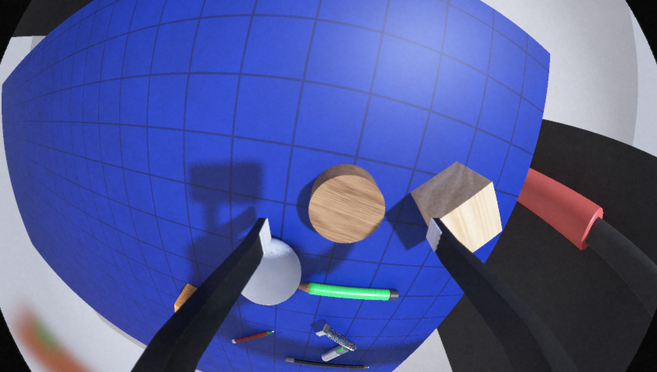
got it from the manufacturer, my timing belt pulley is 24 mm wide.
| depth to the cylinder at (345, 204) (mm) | 143 |
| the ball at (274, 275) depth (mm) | 139 |
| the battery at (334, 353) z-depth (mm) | 249 |
